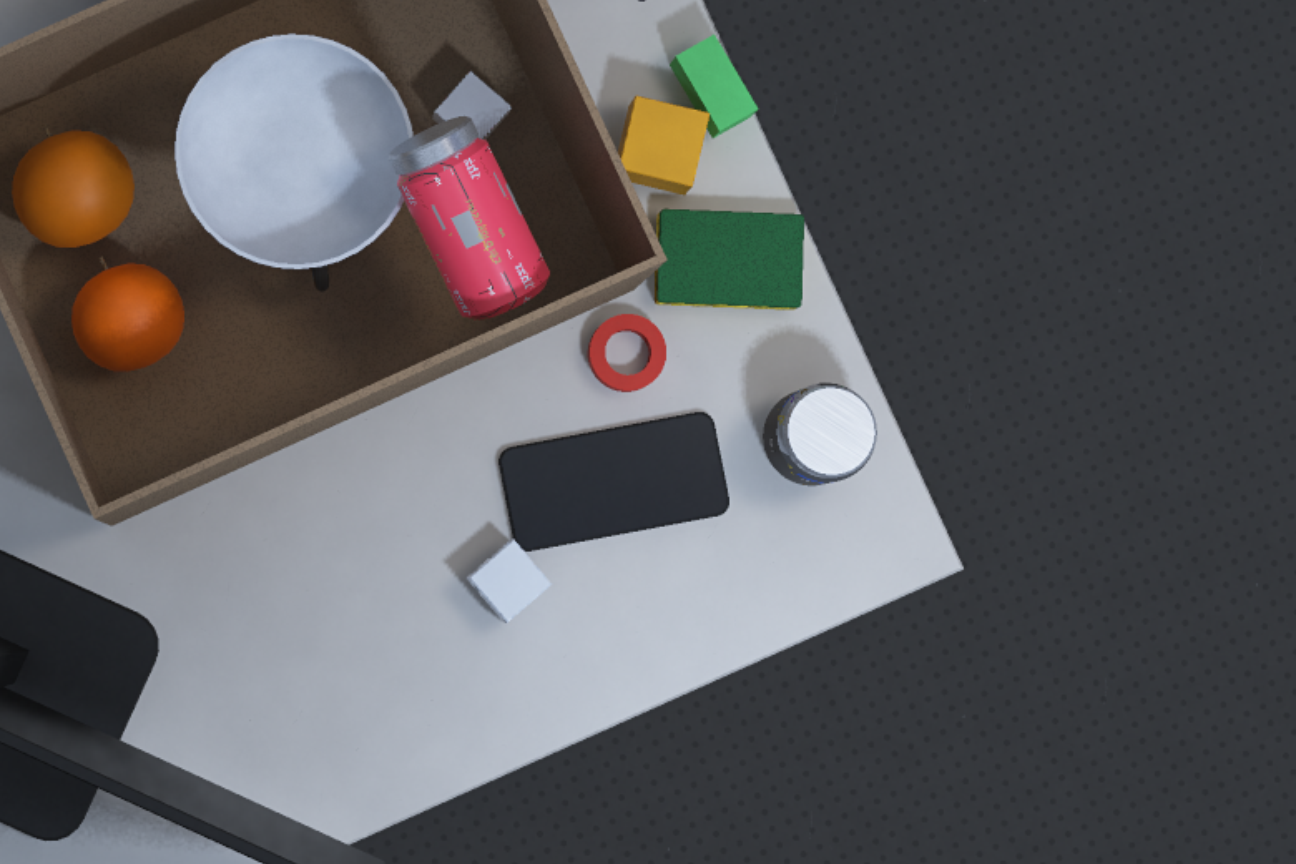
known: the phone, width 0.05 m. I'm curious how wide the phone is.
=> 0.05 m wide.
